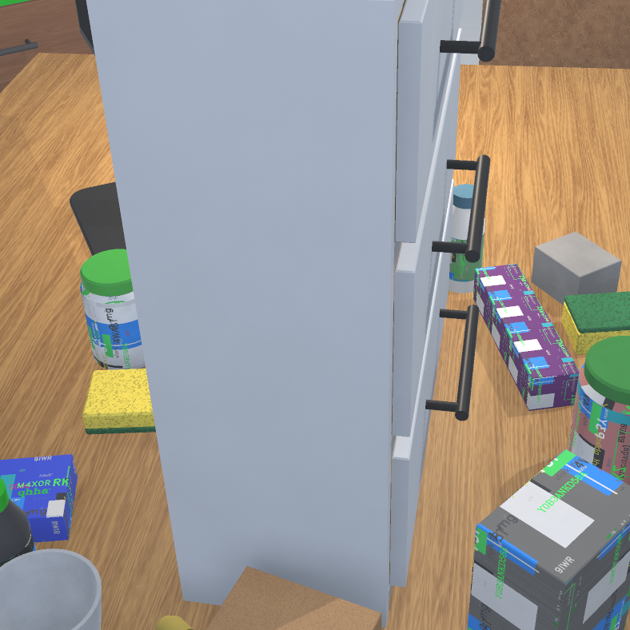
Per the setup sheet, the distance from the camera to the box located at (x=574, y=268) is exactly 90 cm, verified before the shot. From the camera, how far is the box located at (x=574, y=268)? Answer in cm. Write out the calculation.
Distance from the camera ≈ 90.0 cm (as stated)
So the depth is 90.0 cm.
